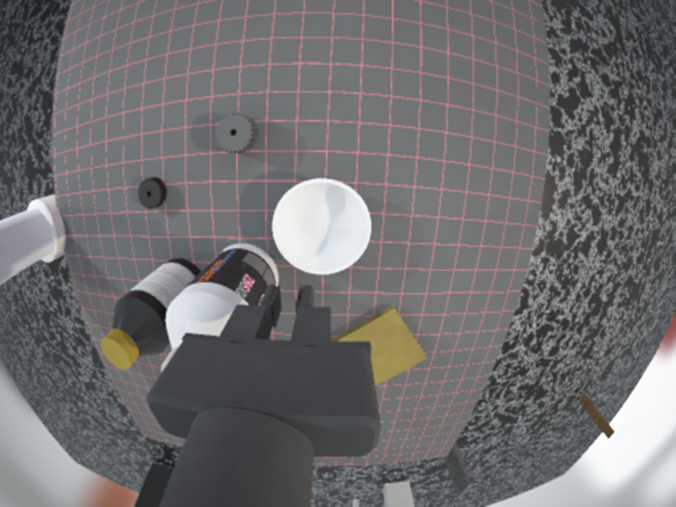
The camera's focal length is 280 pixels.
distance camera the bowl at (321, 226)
25.8 cm
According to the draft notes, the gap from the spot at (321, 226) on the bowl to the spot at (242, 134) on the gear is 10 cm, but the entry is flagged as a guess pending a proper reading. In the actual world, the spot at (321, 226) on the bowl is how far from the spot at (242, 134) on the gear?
10.9 cm
